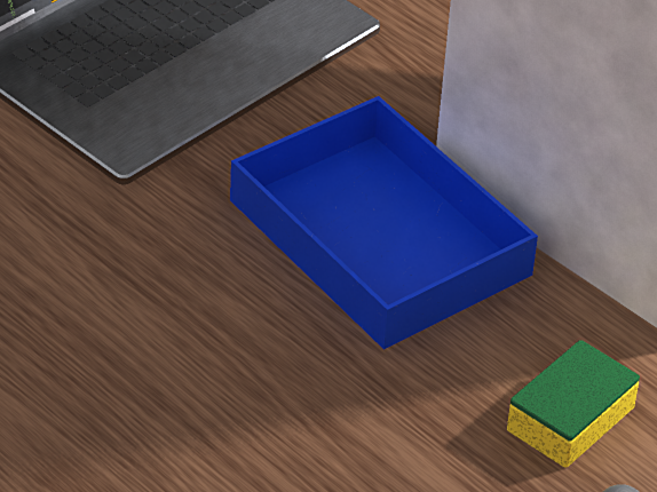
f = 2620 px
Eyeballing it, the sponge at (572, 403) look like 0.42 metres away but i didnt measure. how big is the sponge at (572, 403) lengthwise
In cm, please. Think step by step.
Depth ~ 222.4 cm
Edges: (527, 443), (617, 362)
Span in the image = sqrt((617 - 527)**2 + (443 - 362)**2) = 121 px
True span = depth * span in the image / focal length = 222.4 * 121 / 2620 = 10.3 cm
